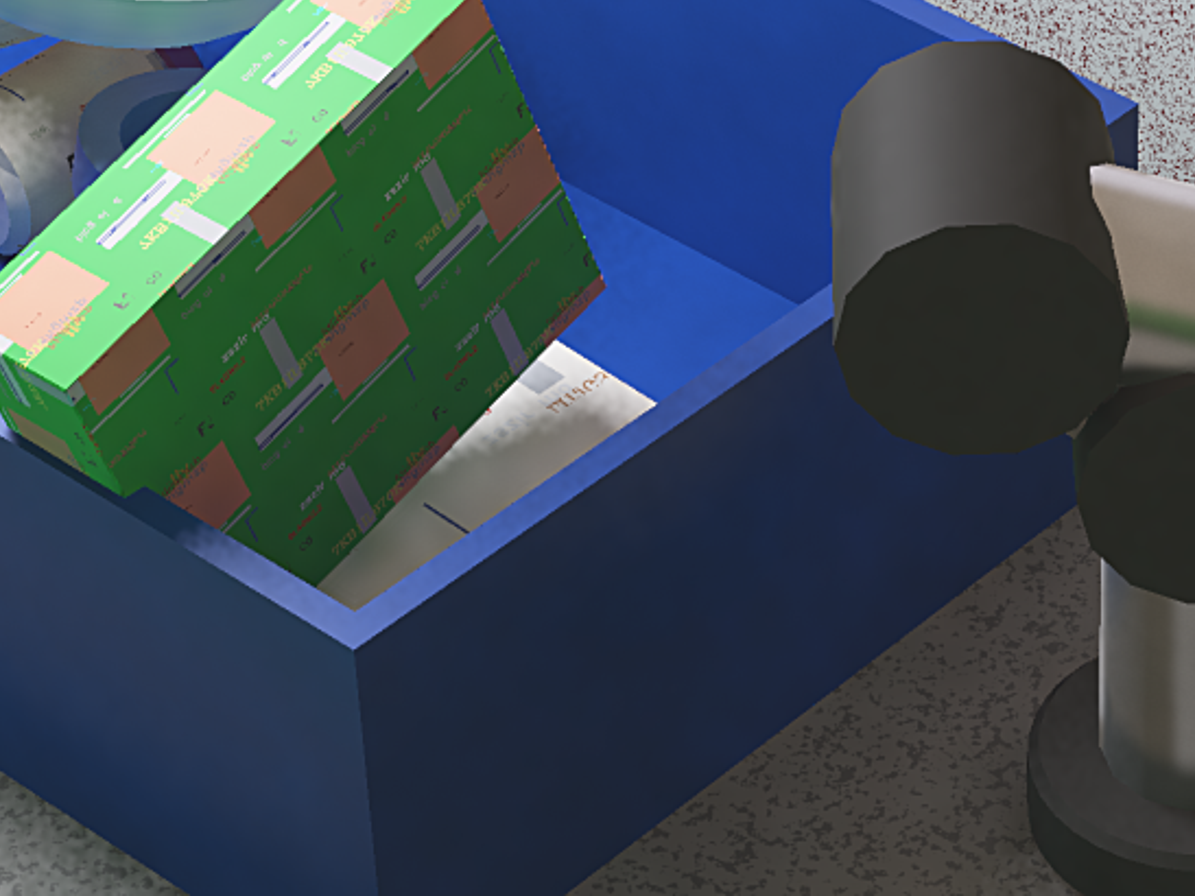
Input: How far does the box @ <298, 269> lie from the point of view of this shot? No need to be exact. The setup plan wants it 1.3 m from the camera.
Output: Approximately 1.8 m
